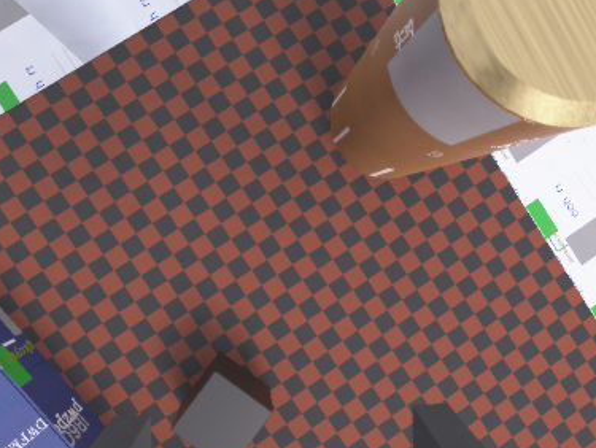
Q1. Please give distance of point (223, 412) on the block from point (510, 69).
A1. 16 cm.

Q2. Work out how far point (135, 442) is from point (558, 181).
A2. 111.2 cm.

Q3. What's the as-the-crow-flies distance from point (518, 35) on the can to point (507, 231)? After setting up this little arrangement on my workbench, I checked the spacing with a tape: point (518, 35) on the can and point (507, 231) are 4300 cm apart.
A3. That 4300 cm doesn't fit this picture. I'd estimate 15.8 cm.

